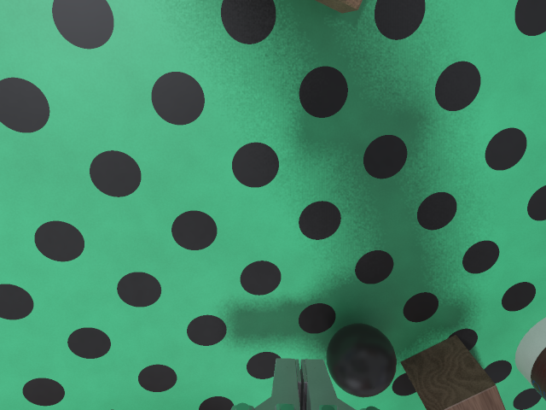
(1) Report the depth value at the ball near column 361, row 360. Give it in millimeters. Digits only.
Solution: 202
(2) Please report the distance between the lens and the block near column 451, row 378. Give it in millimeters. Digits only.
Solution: 228
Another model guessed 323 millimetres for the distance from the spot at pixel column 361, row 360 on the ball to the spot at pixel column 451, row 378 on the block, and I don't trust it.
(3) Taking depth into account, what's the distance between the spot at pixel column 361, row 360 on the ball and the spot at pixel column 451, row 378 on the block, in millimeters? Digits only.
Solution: 70
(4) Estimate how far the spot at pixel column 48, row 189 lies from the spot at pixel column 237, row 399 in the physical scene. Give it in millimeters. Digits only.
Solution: 174
